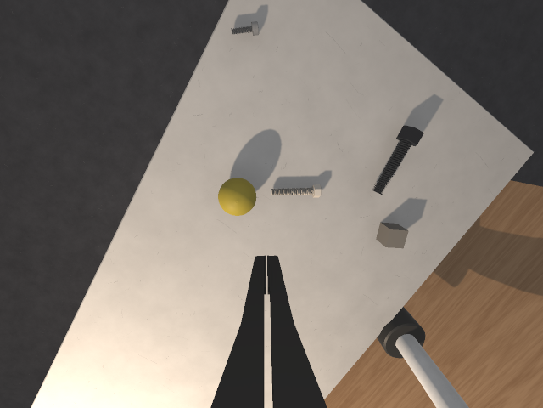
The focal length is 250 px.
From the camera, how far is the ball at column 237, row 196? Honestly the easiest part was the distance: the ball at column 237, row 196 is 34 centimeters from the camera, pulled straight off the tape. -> 34 centimeters.
